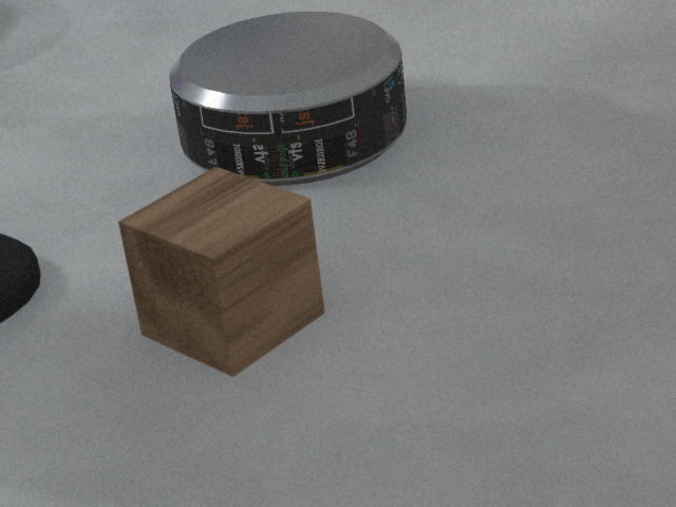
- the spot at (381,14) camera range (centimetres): 64.1
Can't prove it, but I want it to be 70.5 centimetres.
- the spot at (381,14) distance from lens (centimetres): 64.1
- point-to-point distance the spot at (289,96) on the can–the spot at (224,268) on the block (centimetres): 11.2
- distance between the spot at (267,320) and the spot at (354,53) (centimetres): 13.8
